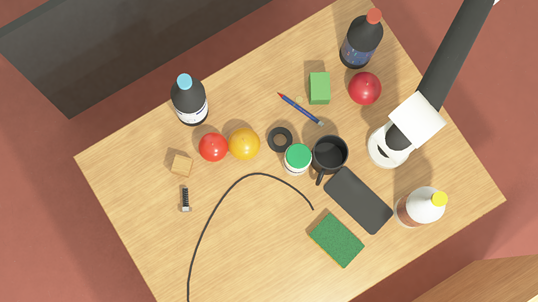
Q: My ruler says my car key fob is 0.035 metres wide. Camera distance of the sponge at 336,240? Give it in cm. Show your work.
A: True span ~ 7.2 cm
Edges: (325, 252), (347, 229)
Span in the image = sqrt((347 - 325)**2 + (252 - 229)**2) = 32 px
Focal length ~ 830 px
Distance from the camera = focal length * true span / span in the image = 830 * 7.2 / 32 = 186.8 cm
